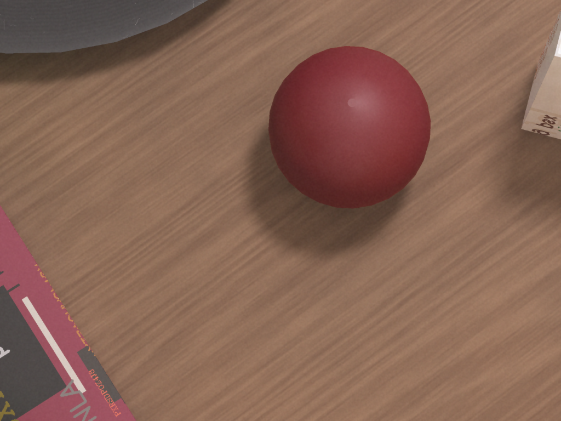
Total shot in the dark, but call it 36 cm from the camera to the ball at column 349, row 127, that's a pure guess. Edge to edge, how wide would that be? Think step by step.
Distance ≈ 56.8 cm
Endpoints: (268, 127), (430, 127)
Apparent size = 430 − 268 = 162 px
Focal length ≈ 1650 px
Actual size = distance × apparent size / focal length = 56.8 × 162 / 1650 = 5.6 cm
